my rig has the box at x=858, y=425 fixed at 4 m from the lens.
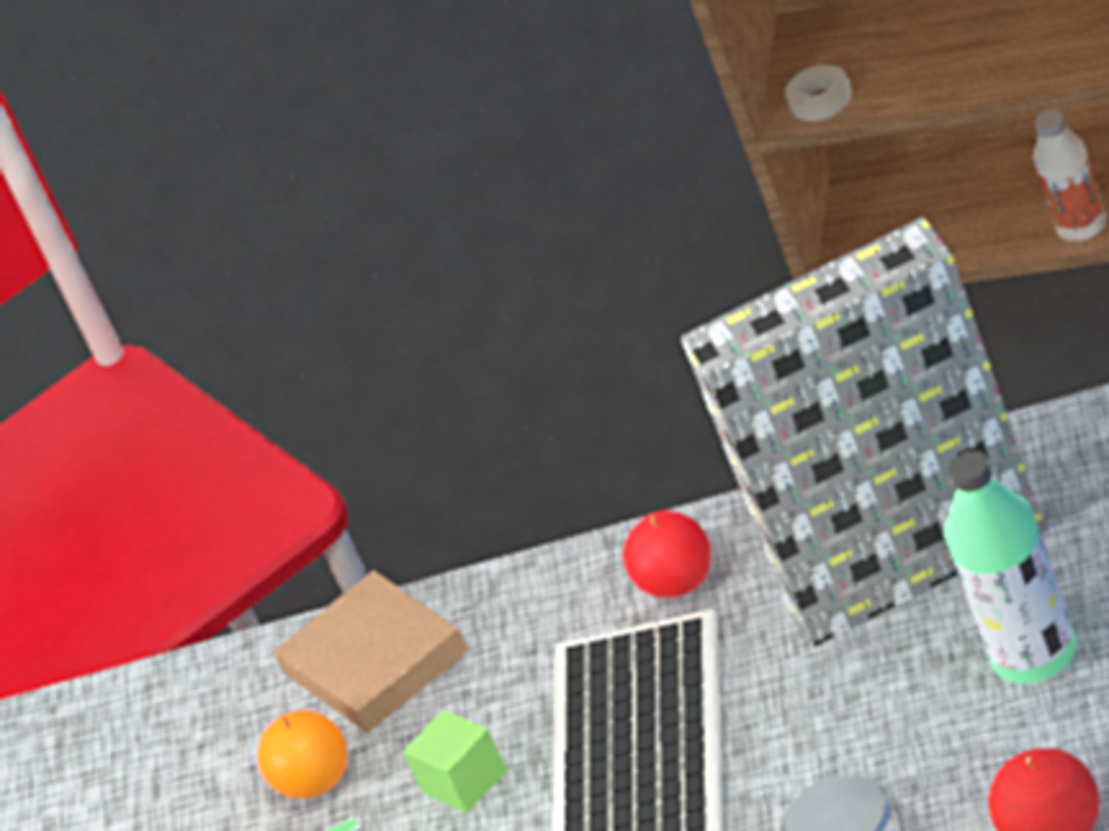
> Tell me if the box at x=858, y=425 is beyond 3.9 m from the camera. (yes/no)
Yes
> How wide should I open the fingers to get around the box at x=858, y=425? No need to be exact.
0.2 m
